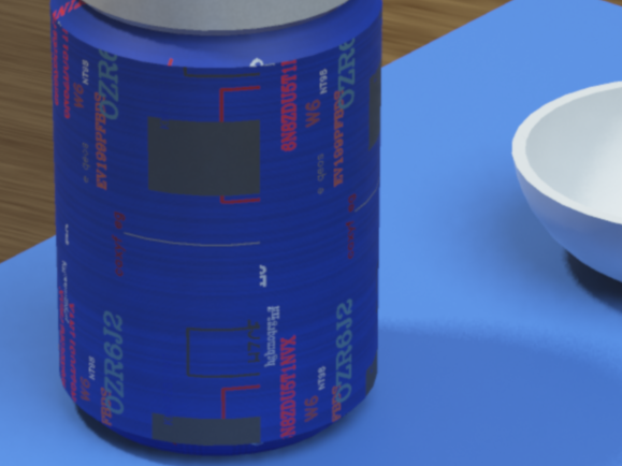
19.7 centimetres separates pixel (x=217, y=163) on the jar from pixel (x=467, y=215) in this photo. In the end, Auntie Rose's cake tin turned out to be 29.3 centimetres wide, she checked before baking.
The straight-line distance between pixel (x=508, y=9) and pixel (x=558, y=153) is 16.2 centimetres.
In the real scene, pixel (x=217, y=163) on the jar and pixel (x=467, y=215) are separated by 19.7 centimetres, point to point.
